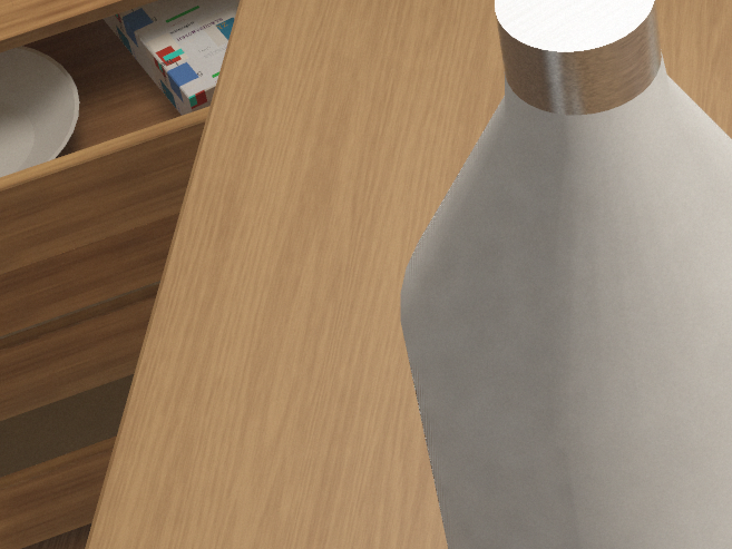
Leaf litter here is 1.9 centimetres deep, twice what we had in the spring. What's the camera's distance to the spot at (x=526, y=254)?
~52.5 centimetres

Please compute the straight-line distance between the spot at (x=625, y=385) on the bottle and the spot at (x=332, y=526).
~31.3 centimetres

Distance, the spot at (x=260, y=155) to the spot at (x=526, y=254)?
~43.1 centimetres

